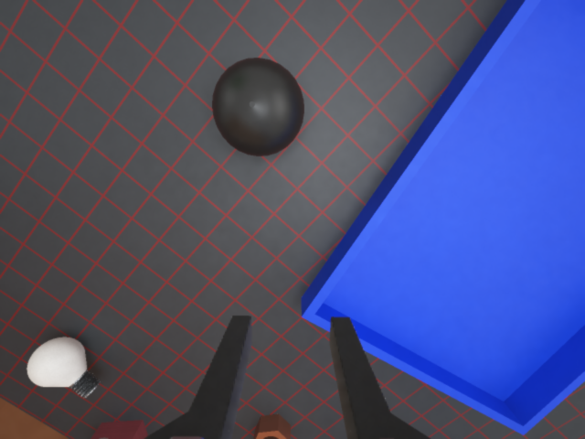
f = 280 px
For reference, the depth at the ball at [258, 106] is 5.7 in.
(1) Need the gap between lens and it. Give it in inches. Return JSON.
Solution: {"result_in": 5.7}
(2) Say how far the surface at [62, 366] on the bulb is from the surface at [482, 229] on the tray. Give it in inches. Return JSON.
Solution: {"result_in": 13.7}
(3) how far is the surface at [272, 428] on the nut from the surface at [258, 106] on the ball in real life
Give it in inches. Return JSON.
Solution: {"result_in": 10.9}
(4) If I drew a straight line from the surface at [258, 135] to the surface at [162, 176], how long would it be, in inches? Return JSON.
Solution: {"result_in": 3.9}
